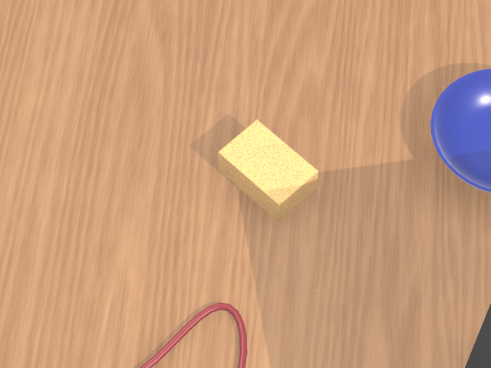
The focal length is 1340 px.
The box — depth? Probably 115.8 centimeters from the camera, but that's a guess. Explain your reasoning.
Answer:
Actual size ≈ 5.4 cm
Opposite edges: (246, 193), (288, 145)
Size in pixels = √((288 − 246)² + (193 − 145)²) = 64 px
Depth = focal length × actual size / size in pixels = 1340 × 5.4 / 64 = 113.1 cm
